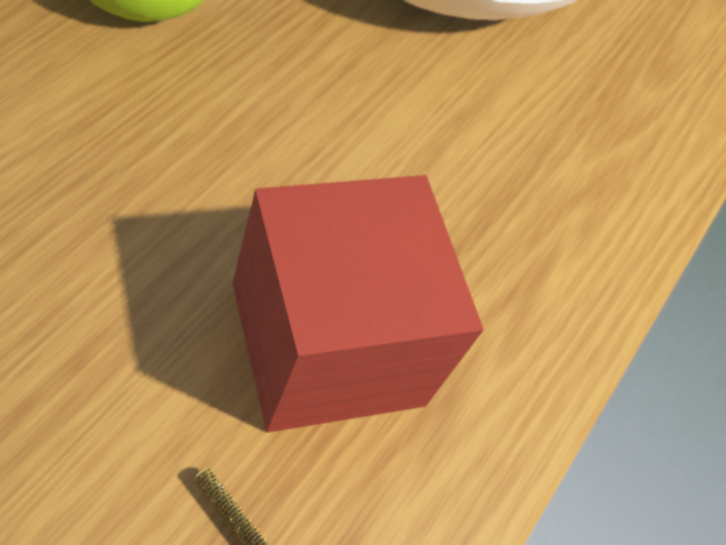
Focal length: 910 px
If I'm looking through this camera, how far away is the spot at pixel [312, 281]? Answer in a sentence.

The spot at pixel [312, 281] has a depth from the camera of 244 mm.

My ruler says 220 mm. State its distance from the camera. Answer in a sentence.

The range from the camera to the spot at pixel [312, 281] is 220 mm.

